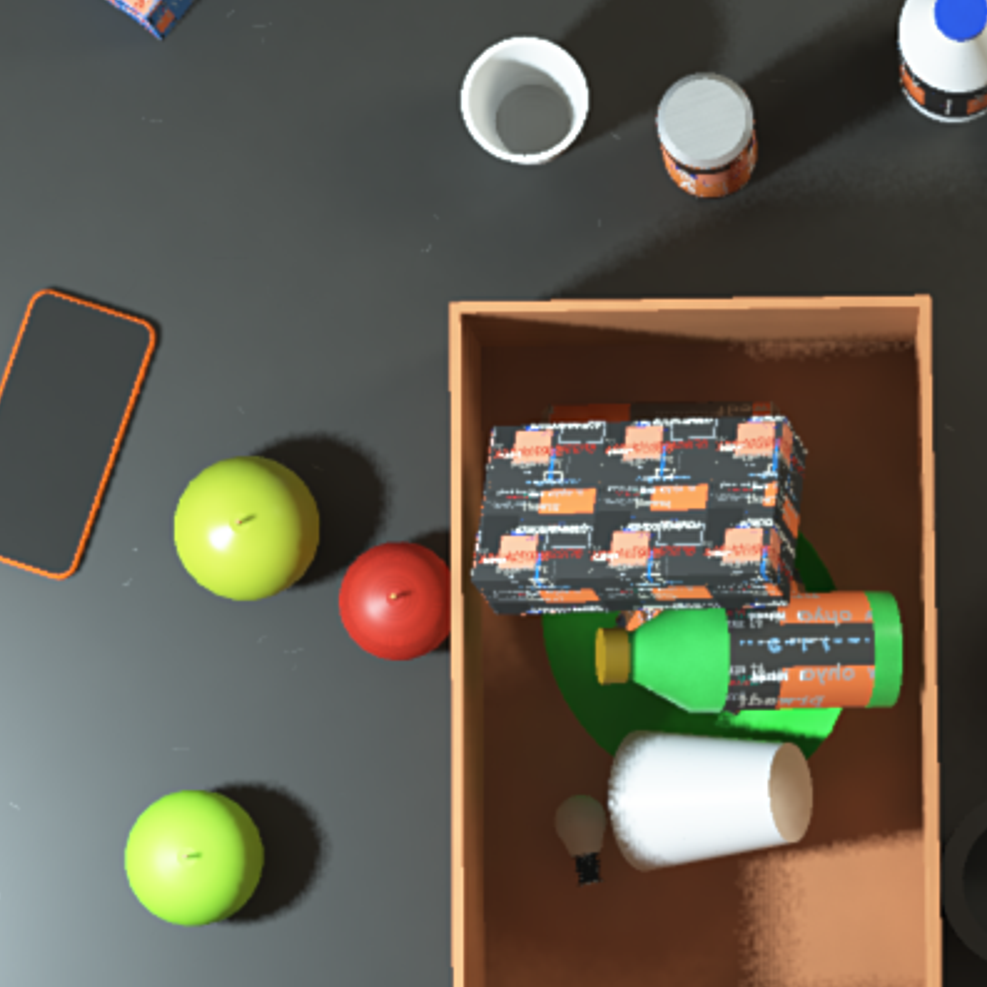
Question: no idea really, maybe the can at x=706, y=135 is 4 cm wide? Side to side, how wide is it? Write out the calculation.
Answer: Depth ~ 291.6 cm
Edge pixels: (662, 141), (754, 130)
Span in the image = sqrt((754 - 662)**2 + (141 - 130)**2) = 93 px
Focal length ~ 5300 px
Real span = depth * span in the image / focal length = 291.6 * 93 / 5300 = 5.1 cm
